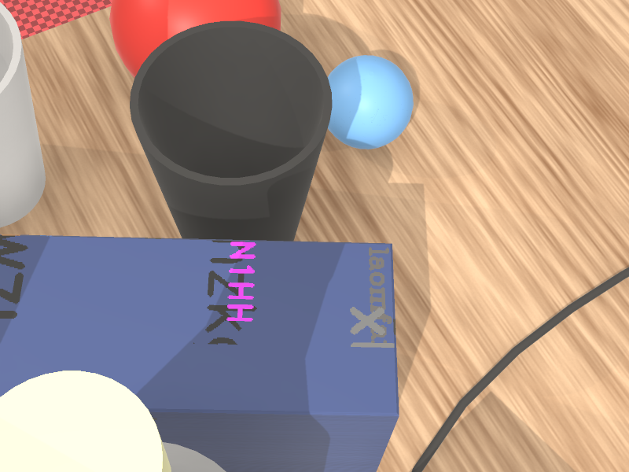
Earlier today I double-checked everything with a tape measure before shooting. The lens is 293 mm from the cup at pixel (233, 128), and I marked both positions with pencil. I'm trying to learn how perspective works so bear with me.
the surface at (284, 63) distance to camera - 264 mm
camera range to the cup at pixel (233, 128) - 293 mm
